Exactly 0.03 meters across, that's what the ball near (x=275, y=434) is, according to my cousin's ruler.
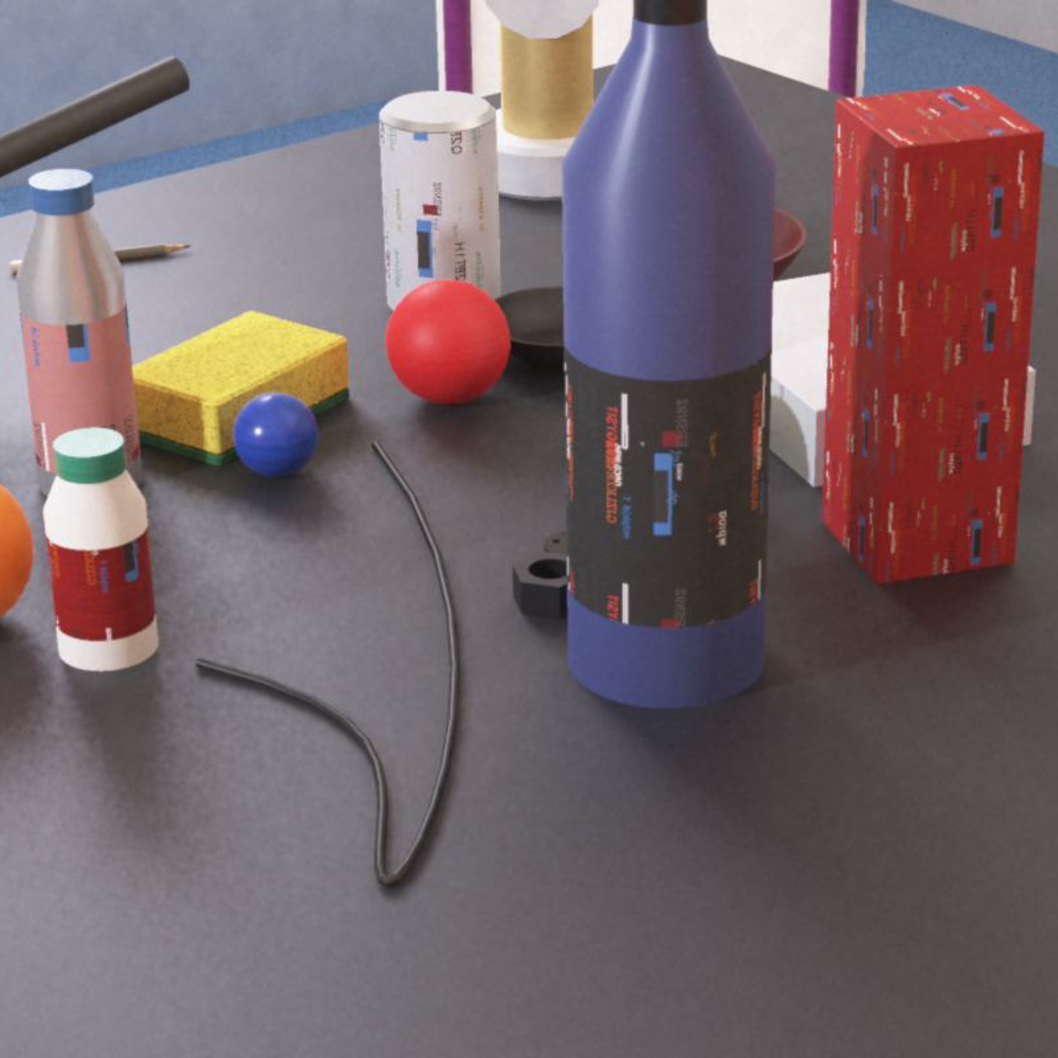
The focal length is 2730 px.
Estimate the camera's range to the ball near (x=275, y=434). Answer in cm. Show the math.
Physical size = 3.0 cm (your figure)
Edges: (245, 405), (304, 463)
Size in the image = √((304 - 245)² + (463 - 405)²) = 83 px
Depth = focal length · physical size / size in the image = 2730 · 3.0 / 83 = 98.7 cm
